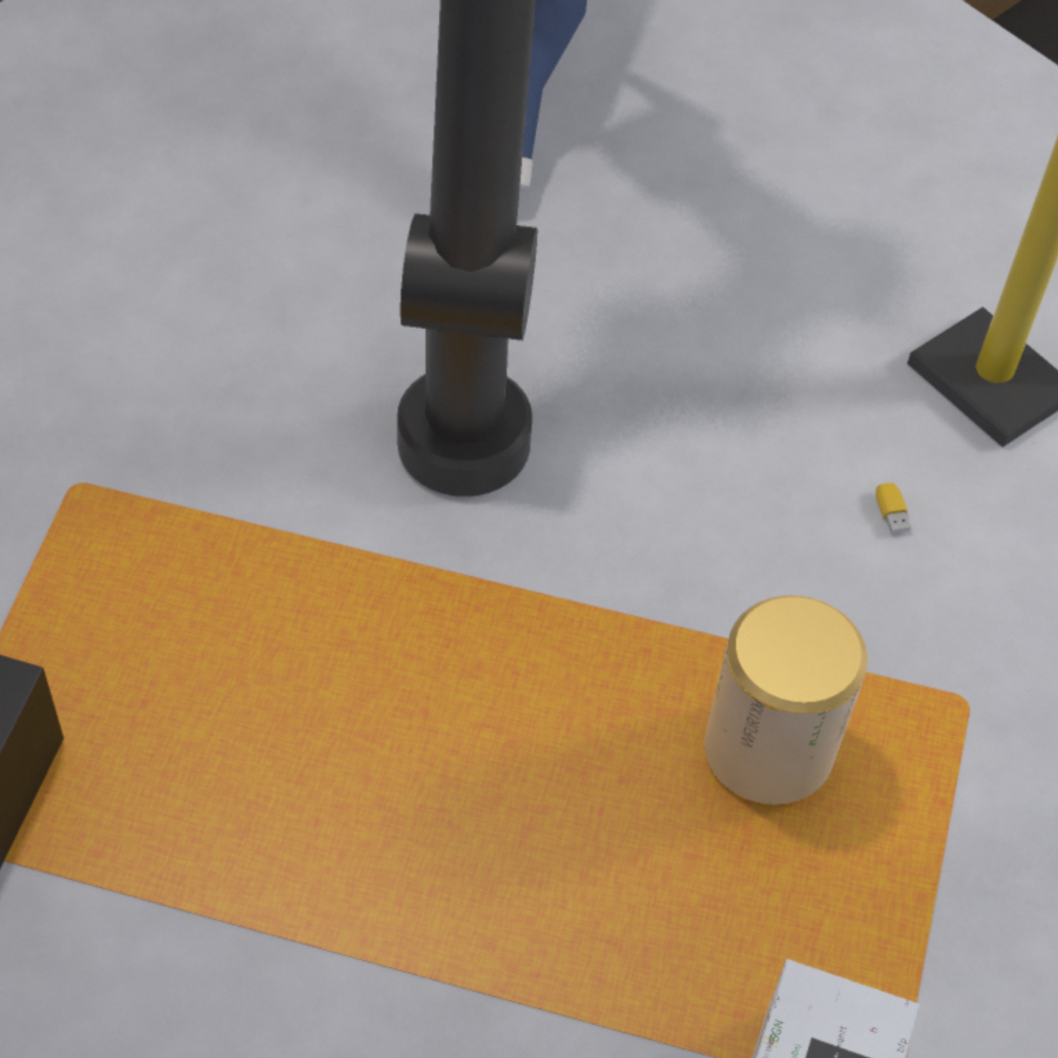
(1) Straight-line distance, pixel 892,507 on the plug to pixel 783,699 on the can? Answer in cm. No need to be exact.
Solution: 24cm
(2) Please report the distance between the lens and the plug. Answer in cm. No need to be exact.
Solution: 126cm
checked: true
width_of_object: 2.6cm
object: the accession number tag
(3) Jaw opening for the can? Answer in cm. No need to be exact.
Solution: 7cm
